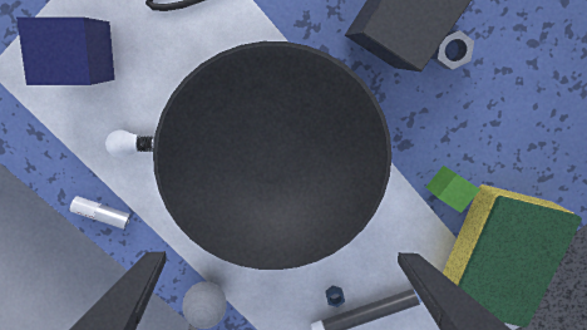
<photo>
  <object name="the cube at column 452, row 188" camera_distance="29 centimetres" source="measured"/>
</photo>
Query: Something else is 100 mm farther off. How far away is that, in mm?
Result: It works out to 390 mm.
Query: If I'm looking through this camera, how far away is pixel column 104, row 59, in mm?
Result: The camera is 248 mm from pixel column 104, row 59.
